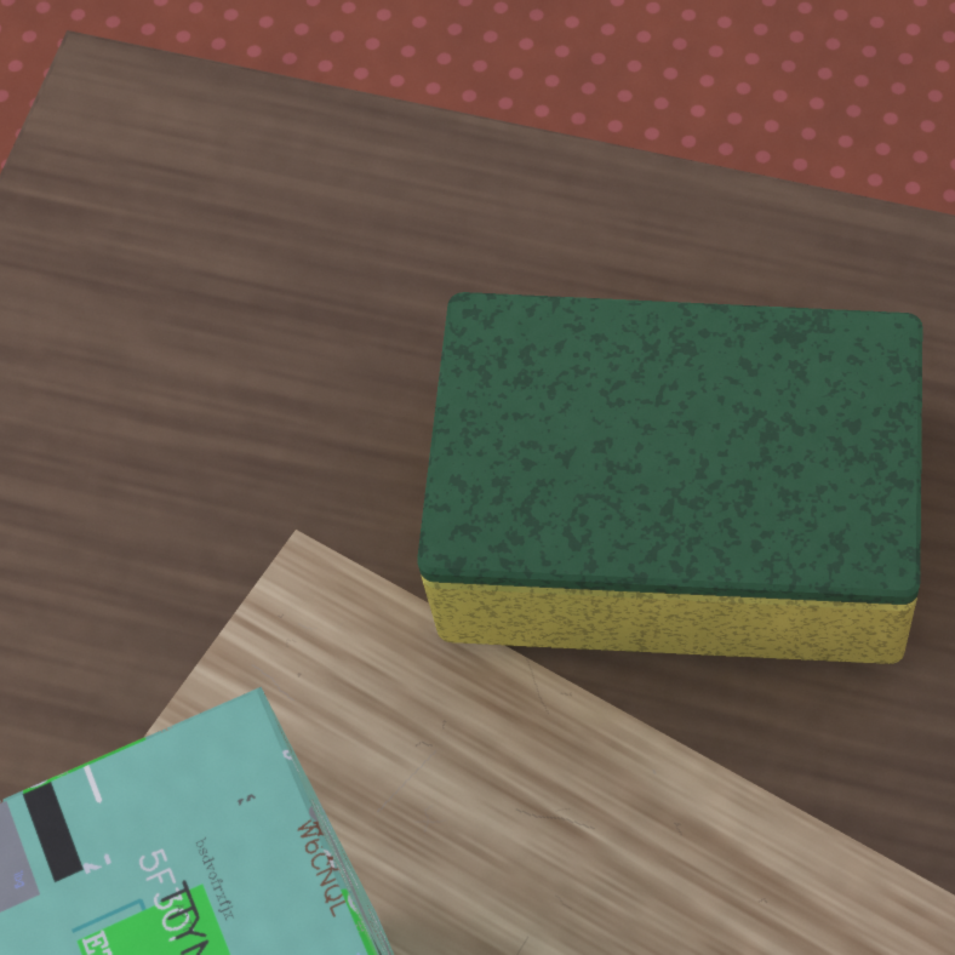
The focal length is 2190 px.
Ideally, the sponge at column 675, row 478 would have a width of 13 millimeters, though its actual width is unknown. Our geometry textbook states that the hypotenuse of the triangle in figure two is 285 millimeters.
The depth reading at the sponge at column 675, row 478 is 439 millimeters.
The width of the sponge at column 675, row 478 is 99 millimeters.
